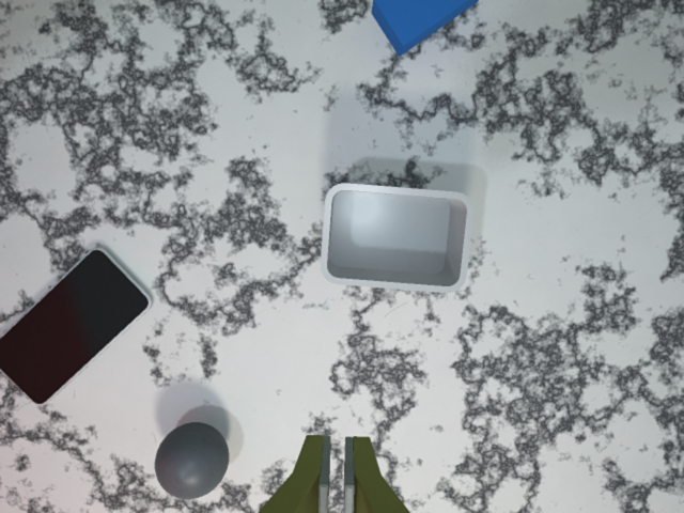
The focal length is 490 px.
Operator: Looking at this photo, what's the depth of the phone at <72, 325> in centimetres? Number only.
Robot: 47.3
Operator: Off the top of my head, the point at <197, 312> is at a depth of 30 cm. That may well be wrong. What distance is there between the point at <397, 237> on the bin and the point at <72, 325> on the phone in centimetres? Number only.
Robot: 32.1
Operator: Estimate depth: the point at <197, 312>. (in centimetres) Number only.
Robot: 47.8
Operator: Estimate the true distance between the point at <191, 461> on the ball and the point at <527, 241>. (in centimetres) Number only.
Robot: 36.4
